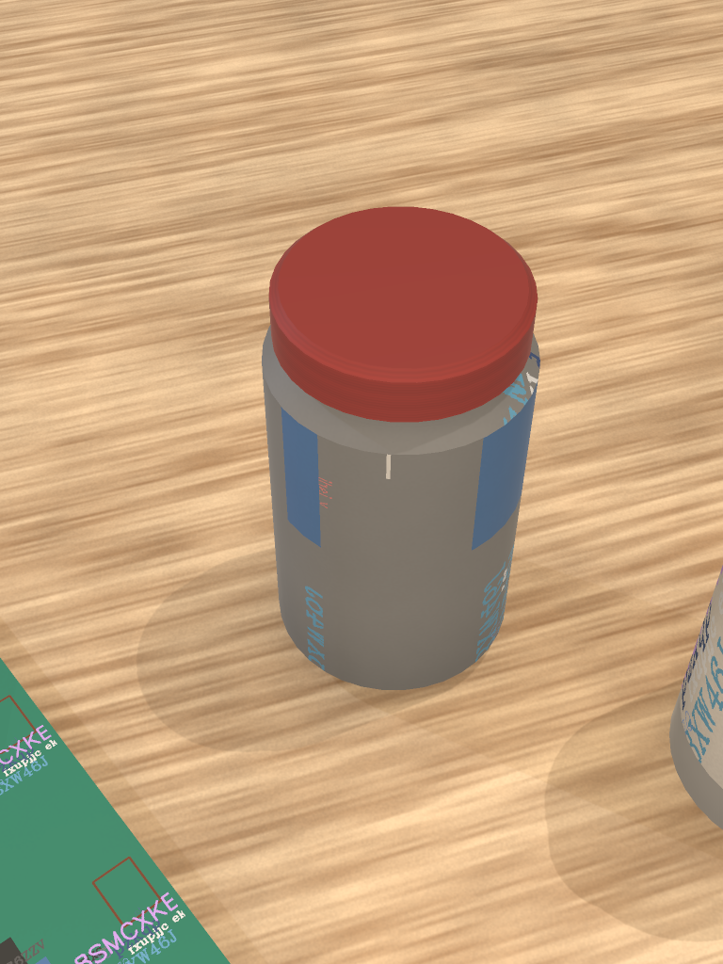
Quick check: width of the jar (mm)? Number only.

58

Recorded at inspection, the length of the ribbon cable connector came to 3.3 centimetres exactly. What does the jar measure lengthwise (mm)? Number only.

121

